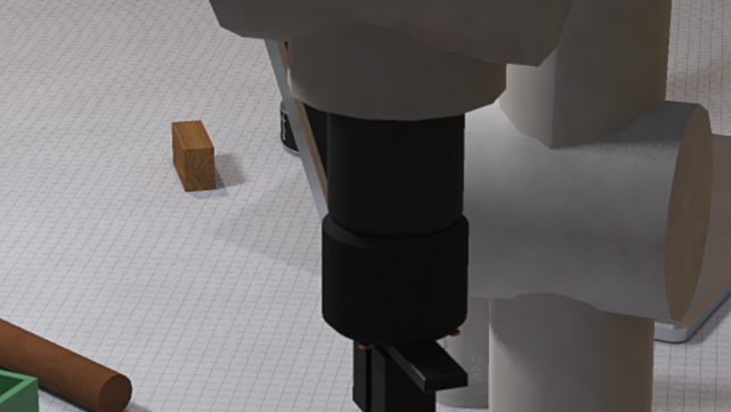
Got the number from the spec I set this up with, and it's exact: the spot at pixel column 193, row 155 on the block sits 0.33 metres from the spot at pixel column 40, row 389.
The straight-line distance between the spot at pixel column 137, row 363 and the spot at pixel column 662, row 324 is 0.31 metres.
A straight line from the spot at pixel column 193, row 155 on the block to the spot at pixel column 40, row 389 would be 0.33 metres long.
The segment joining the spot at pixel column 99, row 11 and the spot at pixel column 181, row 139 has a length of 0.42 metres.
